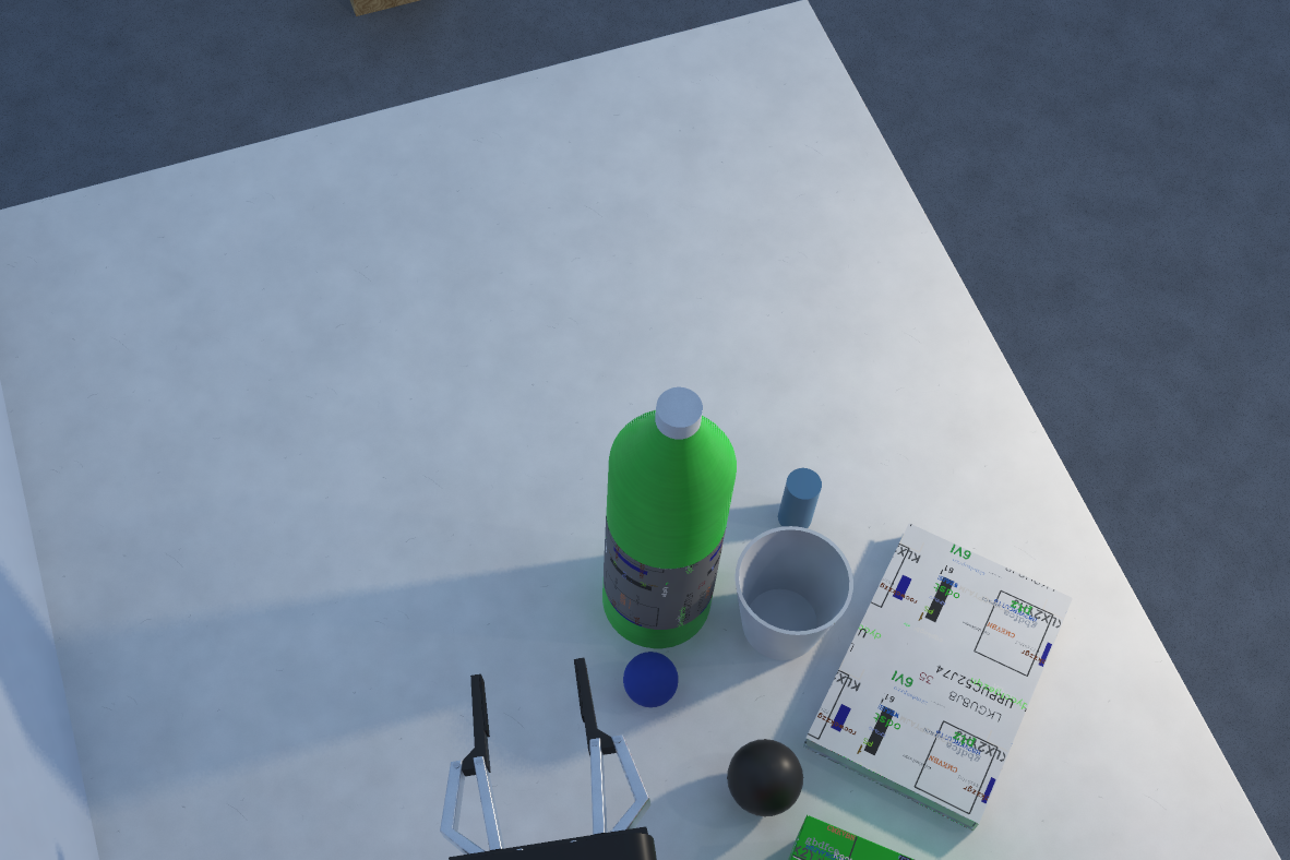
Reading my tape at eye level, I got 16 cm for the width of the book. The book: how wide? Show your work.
Real span = 16.0 cm (given)
Answer: 16.0 cm
